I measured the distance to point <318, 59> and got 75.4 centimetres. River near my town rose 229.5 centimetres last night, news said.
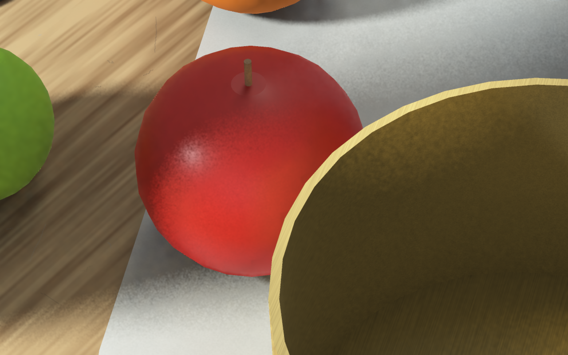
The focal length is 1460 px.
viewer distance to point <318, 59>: 75.4 centimetres
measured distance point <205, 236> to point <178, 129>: 4.6 centimetres
